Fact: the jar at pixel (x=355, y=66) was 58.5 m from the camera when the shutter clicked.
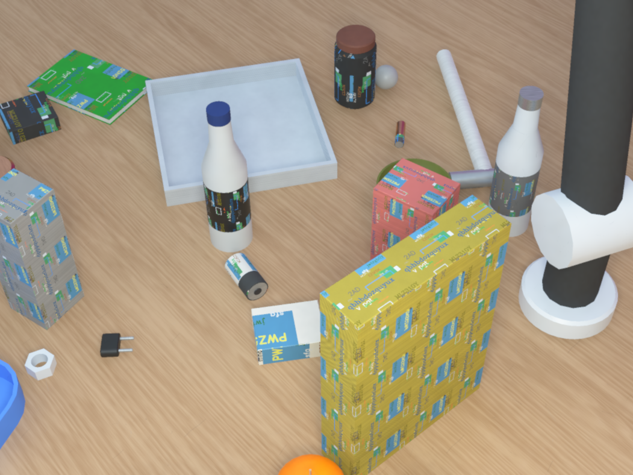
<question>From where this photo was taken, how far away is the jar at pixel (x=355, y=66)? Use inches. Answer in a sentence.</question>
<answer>It looks closer to 58.5 inches, so I'd double-check that 58.5 m.</answer>
